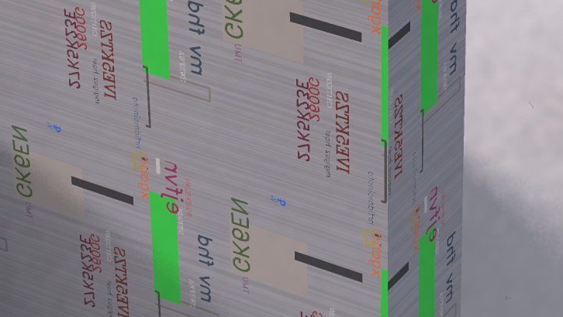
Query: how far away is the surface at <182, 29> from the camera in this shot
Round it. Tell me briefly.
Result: 93 cm.
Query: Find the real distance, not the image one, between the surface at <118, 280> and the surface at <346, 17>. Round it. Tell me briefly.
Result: roughly 17 cm
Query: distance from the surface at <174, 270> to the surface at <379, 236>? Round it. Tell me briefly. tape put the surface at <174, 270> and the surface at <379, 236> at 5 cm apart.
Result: 5 cm
